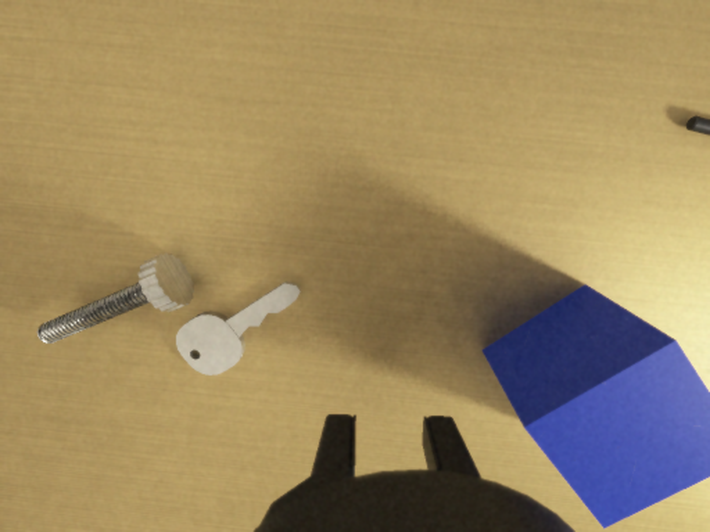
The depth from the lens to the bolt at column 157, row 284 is 122 mm.
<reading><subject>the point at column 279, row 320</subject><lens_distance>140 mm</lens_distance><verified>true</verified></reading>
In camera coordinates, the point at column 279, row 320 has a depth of 140 mm.
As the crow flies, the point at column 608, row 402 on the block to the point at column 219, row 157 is 130 mm.
